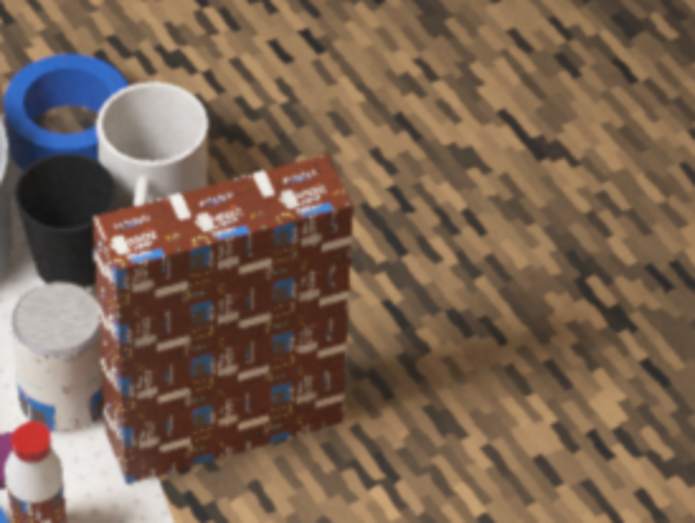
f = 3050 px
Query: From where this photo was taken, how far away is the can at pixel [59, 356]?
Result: 7.8 ft
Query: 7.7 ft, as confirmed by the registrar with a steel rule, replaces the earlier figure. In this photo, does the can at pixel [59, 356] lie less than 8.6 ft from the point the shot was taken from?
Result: yes
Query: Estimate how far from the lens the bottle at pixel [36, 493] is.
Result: 7.5 ft
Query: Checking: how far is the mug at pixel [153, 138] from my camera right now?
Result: 8.5 ft
